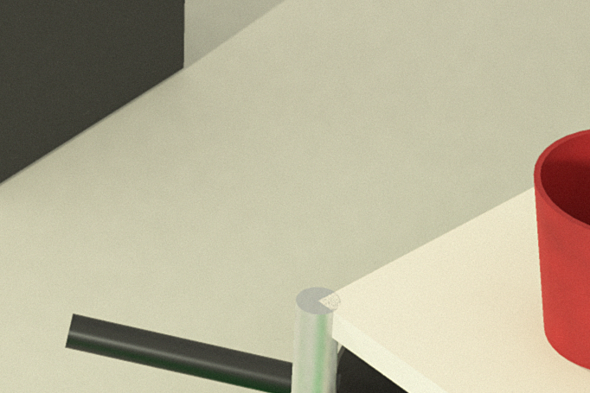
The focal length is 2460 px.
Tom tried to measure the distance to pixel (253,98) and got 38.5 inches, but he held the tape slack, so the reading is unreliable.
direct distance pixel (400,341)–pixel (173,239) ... 69.2 inches
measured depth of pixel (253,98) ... 123.2 inches
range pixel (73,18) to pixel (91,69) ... 3.6 inches
